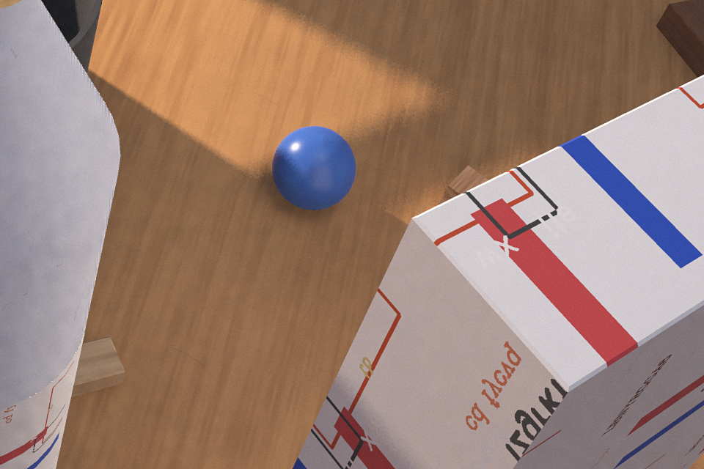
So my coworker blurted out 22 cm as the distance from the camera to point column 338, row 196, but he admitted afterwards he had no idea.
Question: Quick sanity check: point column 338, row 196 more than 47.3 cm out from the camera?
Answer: Yep

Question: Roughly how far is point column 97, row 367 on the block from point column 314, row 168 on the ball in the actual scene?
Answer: 15 cm

